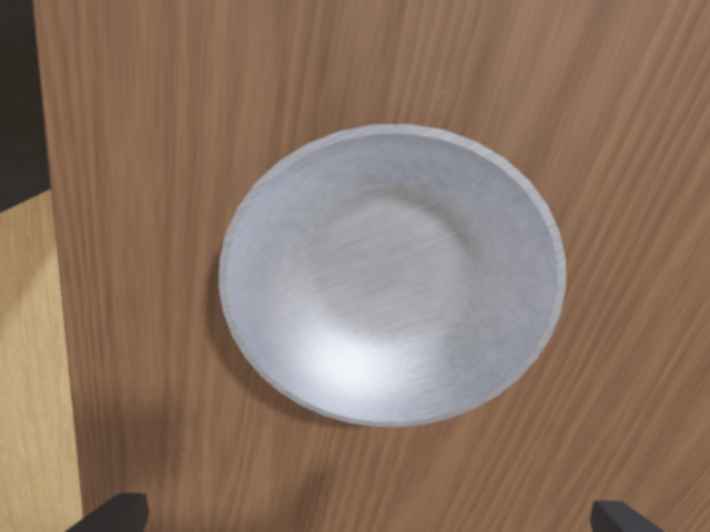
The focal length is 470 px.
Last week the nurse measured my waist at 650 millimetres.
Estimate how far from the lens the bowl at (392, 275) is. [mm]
~212 millimetres
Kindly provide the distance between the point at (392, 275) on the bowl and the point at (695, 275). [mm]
~135 millimetres
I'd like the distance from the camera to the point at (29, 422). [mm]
~1316 millimetres
